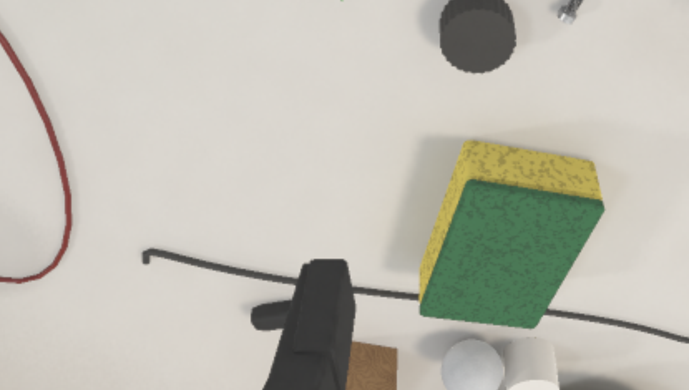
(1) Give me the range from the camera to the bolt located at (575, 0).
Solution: 28.9 cm.
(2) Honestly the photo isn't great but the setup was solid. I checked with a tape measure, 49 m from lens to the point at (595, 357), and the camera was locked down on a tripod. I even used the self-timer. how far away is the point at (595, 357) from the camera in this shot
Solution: Roughly 48.8 cm. The 49 m figure must have the wrong number or unit.
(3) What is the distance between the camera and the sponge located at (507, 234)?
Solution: 35.2 cm.
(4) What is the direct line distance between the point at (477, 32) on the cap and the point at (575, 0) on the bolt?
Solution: 4.1 cm.
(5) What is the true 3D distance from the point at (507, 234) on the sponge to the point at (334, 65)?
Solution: 11.3 cm.
